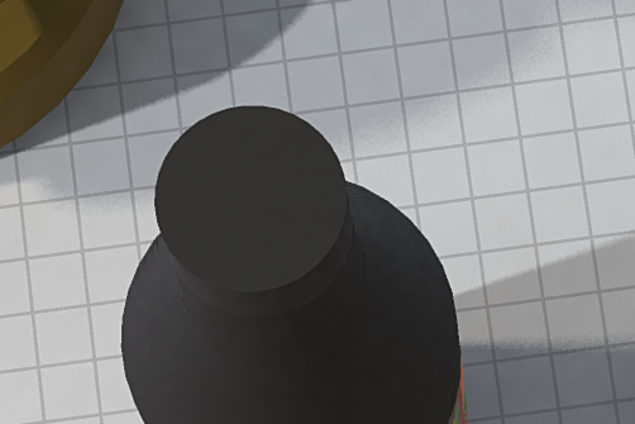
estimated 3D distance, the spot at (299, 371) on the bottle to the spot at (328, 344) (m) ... 0.01
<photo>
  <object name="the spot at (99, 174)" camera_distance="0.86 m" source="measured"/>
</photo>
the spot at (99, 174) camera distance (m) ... 0.86
